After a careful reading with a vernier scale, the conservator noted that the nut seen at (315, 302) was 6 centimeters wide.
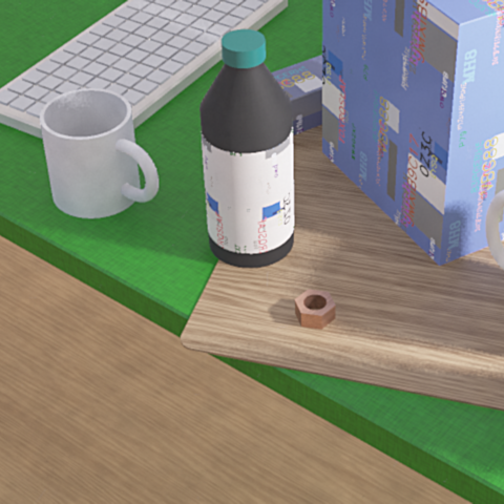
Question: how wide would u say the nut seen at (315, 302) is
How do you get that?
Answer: Real size ≈ 6.0 cm, as given
Answer: 6.0 cm
